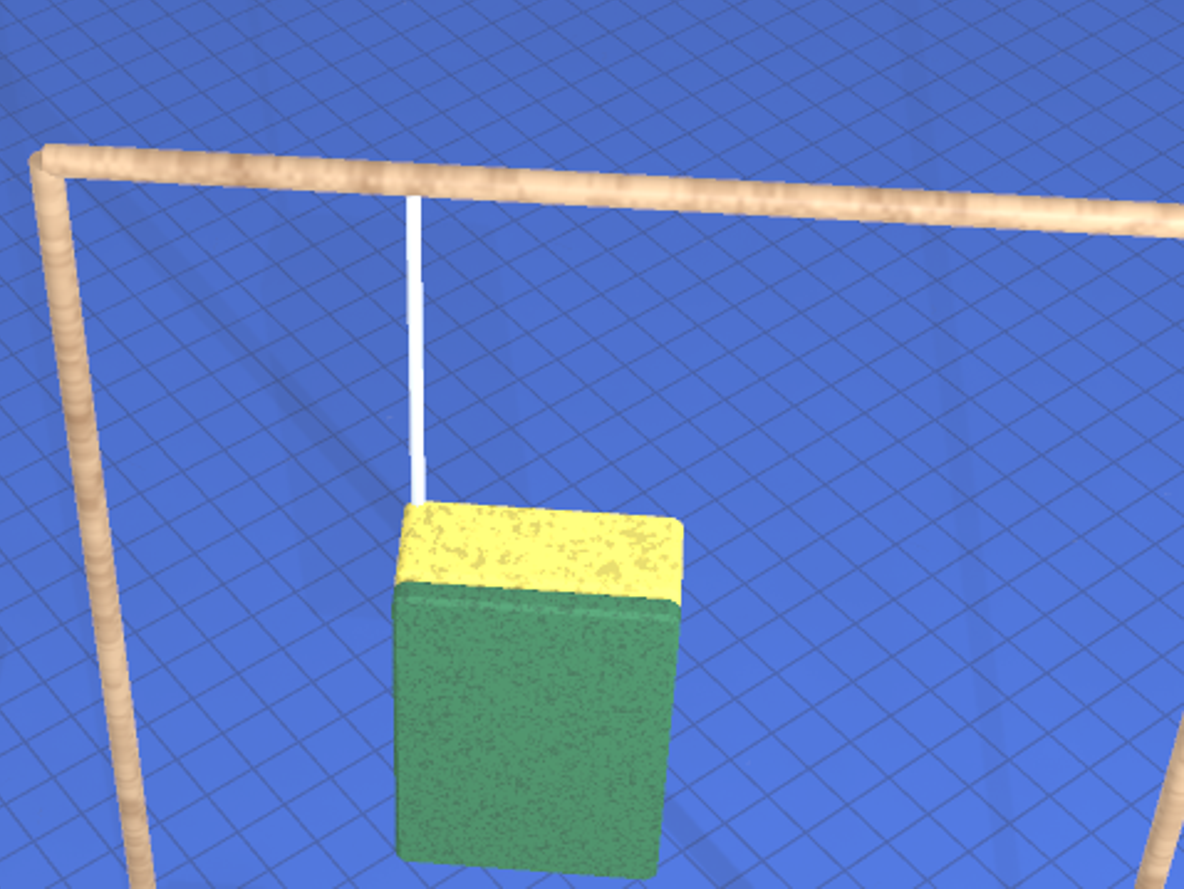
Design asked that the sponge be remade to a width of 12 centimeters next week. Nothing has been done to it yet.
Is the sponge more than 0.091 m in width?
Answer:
No.
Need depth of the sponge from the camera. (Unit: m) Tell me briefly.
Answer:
The distance between the lens and the sponge is 0.568 m.
